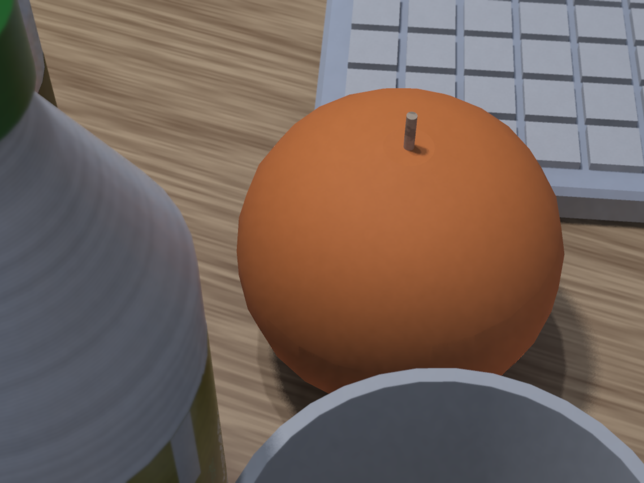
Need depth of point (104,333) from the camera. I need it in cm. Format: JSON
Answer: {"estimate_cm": 15.2}
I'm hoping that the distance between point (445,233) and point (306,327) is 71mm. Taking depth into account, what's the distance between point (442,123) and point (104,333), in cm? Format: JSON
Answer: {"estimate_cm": 13.1}
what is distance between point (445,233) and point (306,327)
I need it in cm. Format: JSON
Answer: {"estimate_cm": 3.9}
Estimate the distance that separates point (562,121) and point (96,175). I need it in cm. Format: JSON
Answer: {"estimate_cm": 22.3}
